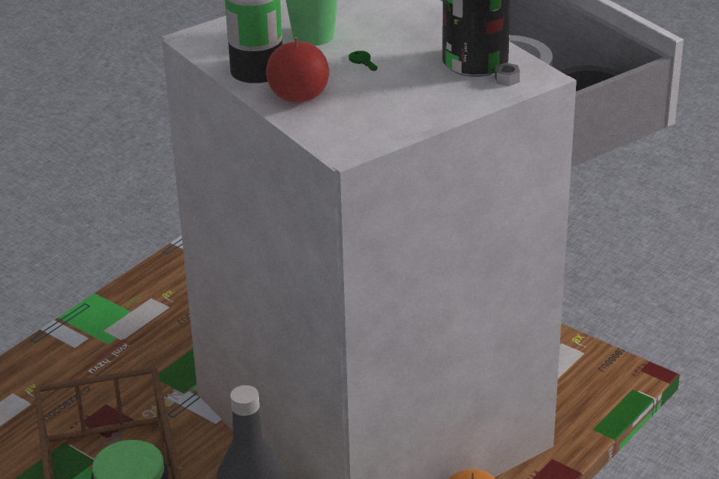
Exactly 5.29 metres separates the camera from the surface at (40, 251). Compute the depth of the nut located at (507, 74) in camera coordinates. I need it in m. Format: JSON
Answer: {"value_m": 2.37}
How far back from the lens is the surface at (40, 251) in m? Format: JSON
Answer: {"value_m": 5.29}
